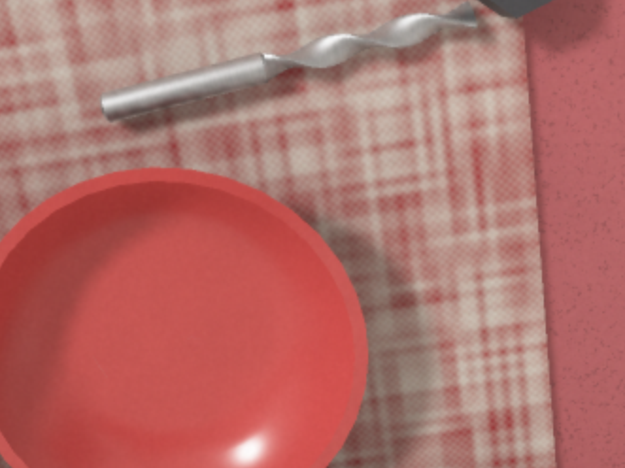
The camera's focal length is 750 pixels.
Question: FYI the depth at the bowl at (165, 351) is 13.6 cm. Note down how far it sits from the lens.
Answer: 13.6 cm

